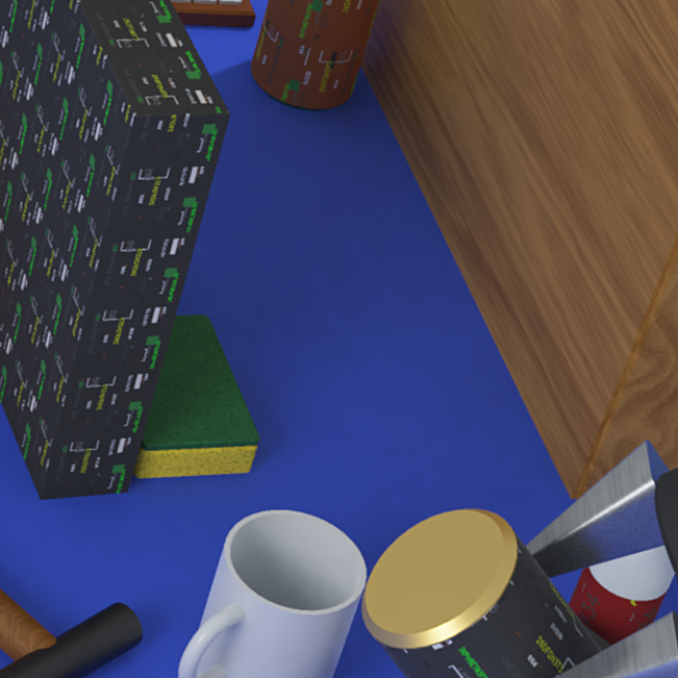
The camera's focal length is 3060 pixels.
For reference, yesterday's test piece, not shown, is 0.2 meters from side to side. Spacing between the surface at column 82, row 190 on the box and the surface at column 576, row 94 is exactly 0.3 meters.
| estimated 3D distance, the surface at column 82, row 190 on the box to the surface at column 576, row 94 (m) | 0.3 |
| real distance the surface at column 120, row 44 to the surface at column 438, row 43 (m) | 0.4 |
